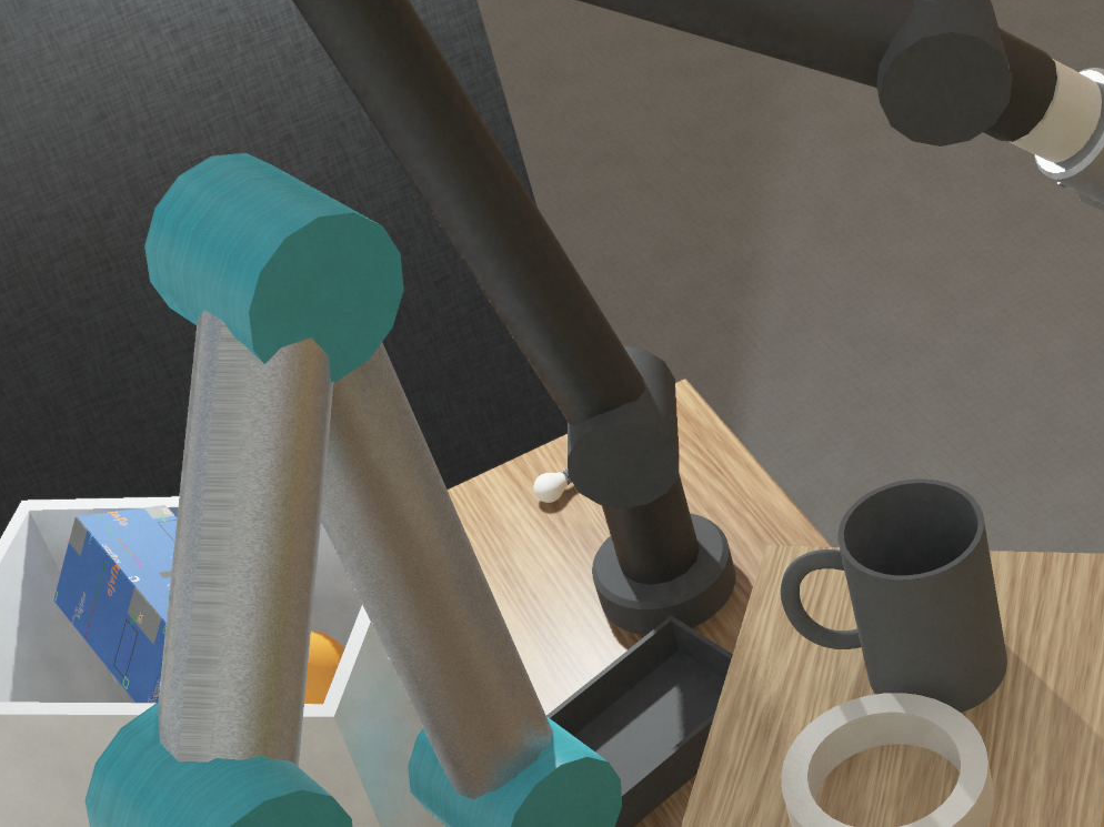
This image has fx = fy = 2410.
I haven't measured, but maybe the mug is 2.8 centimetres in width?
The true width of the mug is 11.1 centimetres.
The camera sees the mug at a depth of 119.3 centimetres.
